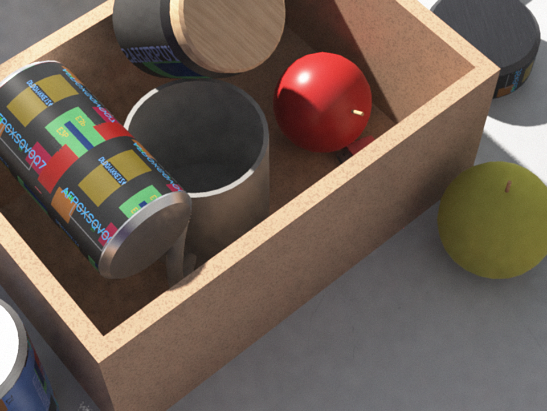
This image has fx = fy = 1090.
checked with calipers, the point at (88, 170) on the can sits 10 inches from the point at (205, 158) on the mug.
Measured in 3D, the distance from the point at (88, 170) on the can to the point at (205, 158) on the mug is 10 inches.
